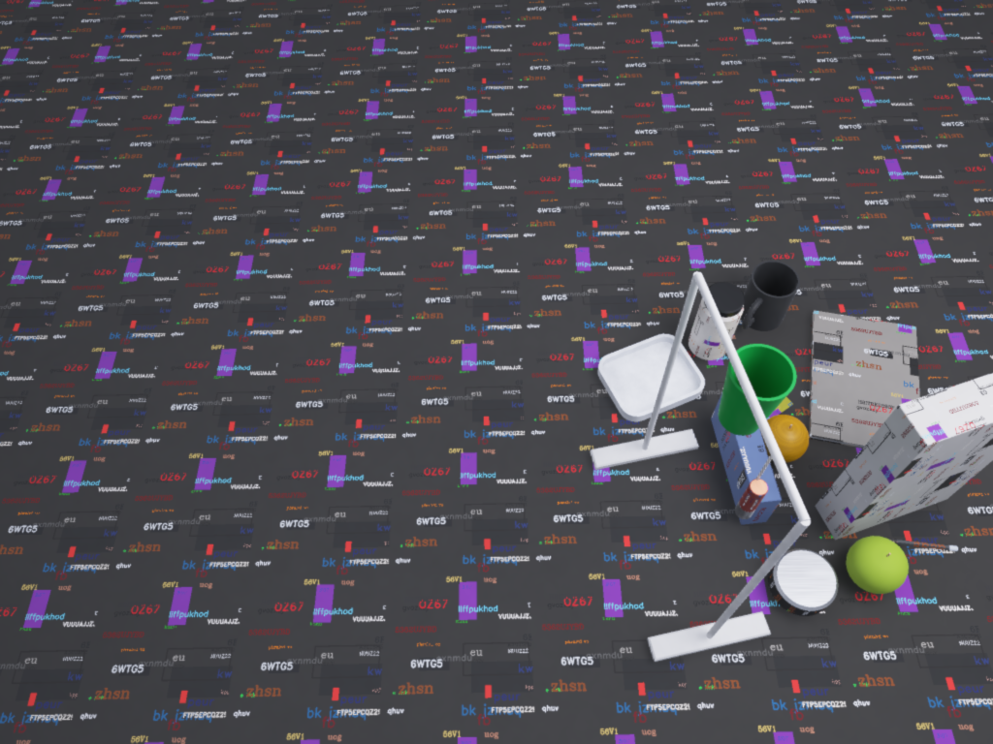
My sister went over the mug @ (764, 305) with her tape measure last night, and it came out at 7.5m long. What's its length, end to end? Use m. It looks closer to 0.114m, so I'd double-check that 7.5m.
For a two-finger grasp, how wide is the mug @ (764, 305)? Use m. 0.069m.
